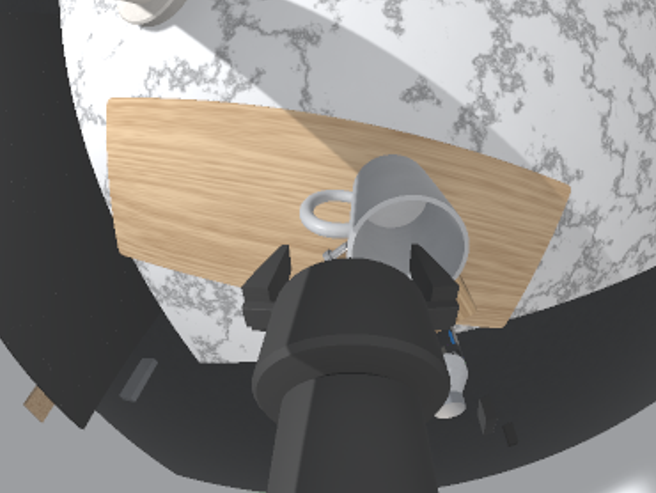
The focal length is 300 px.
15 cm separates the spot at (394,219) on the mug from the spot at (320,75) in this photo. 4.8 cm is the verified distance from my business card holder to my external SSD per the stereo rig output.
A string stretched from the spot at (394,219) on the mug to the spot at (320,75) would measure 15 cm.
